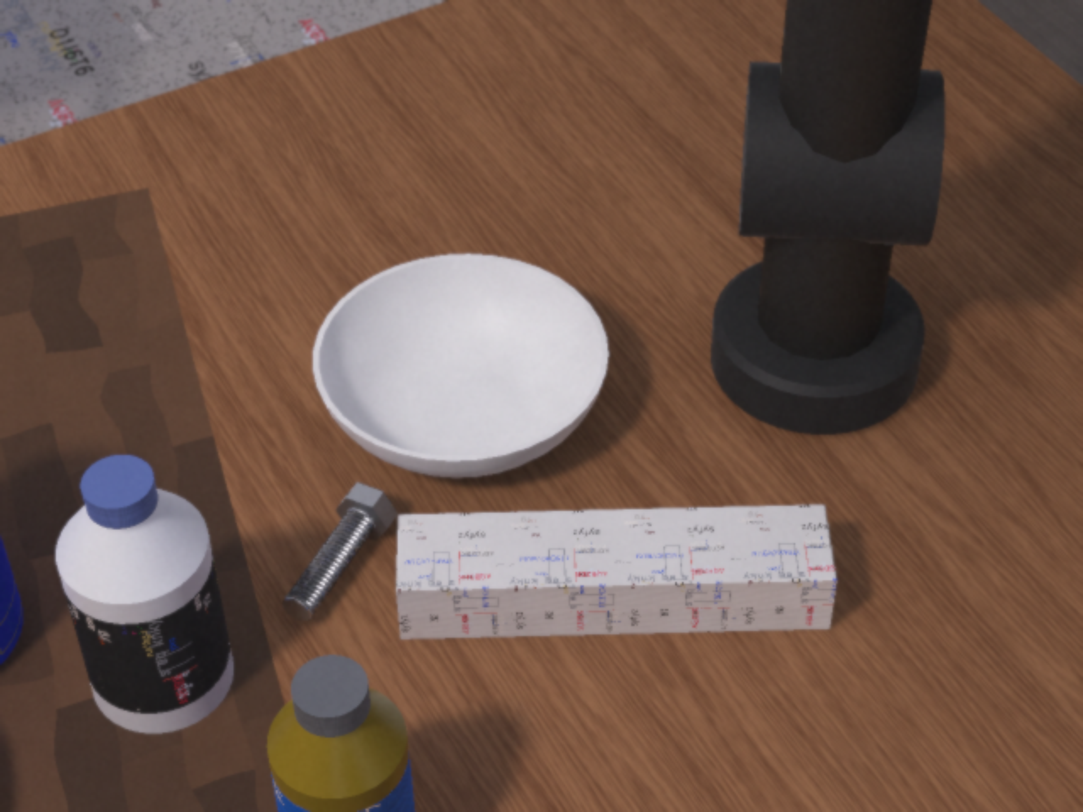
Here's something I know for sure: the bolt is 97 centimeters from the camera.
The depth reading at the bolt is 97 centimeters.
